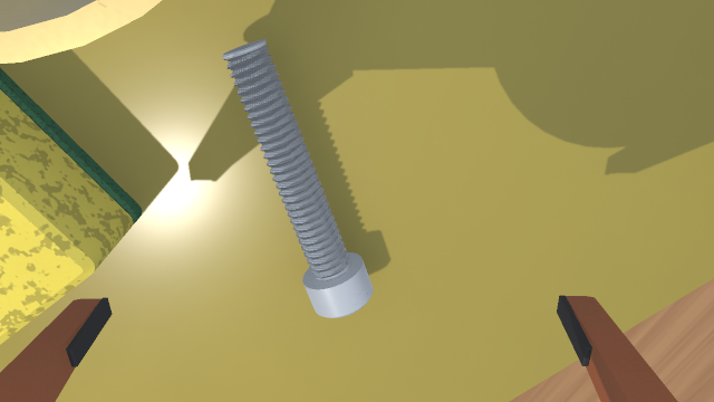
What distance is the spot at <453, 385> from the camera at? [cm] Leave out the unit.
19.2
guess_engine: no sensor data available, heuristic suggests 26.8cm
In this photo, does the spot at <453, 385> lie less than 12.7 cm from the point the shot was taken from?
No.
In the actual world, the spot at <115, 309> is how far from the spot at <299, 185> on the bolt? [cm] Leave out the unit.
8.2
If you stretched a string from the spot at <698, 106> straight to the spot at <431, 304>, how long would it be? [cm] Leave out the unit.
9.4
